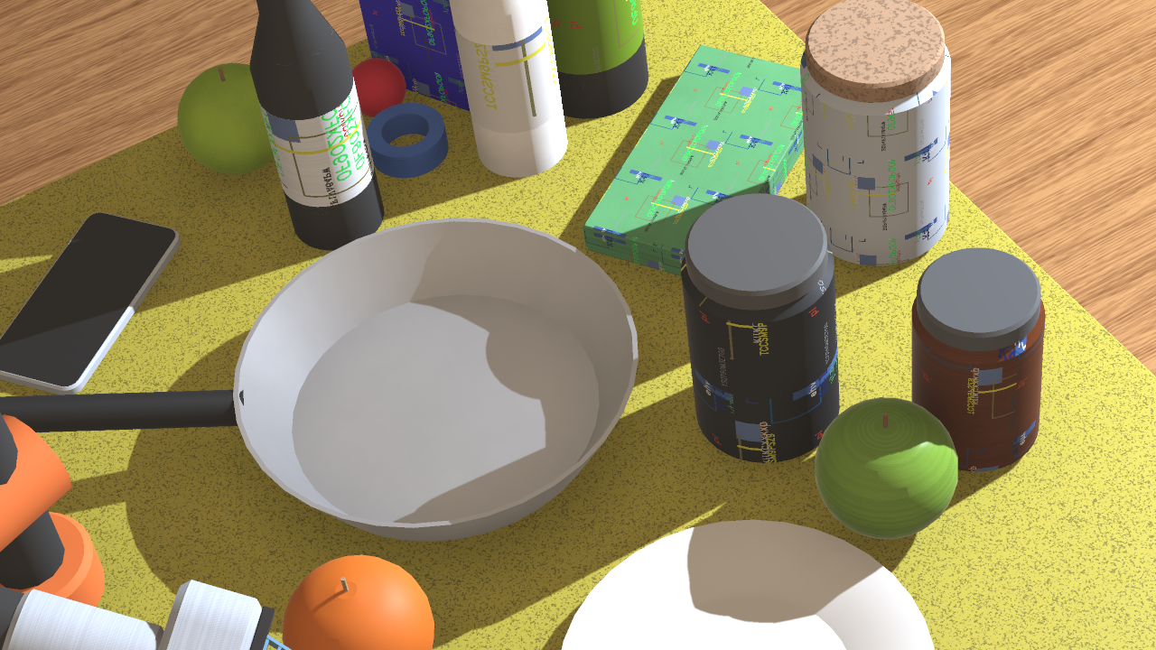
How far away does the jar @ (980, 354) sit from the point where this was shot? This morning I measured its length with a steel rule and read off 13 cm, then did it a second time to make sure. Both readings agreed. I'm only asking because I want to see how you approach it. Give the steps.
Physical size ≈ 13.0 cm (given)
Opposite edges: (978, 247), (978, 471)
Size in the image = 471 - 247 = 224 px
Focal length ≈ 2400 px
Distance from the camera = focal length · physical size / size in the image = 2400 · 13.0 / 224 = 139.3 cm
